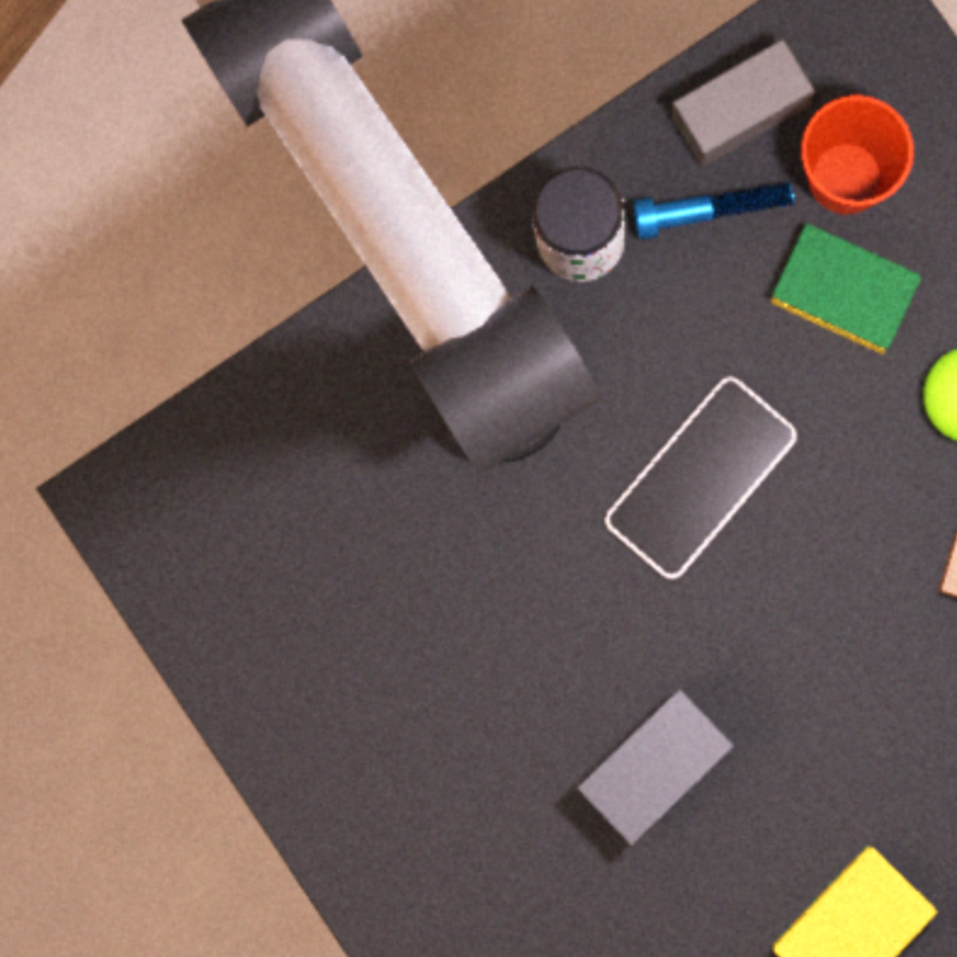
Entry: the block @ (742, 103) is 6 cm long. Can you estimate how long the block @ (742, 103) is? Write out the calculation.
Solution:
True size = 6.0 cm (from the question)
There's nothing to calculate: the length is 6.0 cm.
